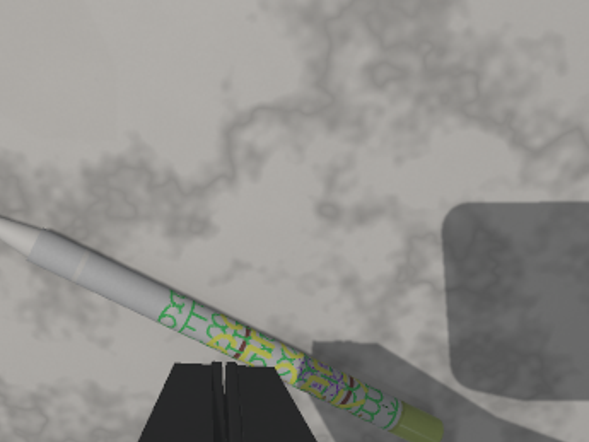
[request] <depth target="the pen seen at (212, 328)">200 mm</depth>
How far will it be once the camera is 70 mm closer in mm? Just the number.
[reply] 130
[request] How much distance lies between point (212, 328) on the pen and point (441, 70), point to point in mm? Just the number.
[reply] 89
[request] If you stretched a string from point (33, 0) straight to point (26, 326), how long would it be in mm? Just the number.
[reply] 92
